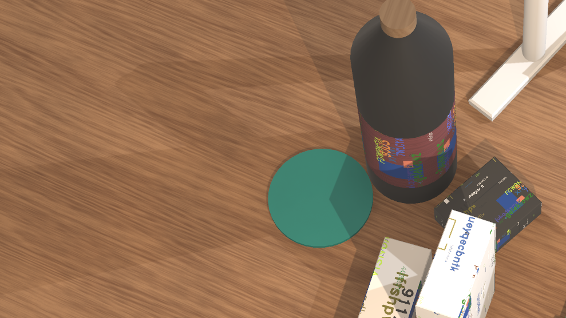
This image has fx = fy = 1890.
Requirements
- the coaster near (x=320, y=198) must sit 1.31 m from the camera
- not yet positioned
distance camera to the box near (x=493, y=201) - 1.77 m.
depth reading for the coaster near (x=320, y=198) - 1.82 m.
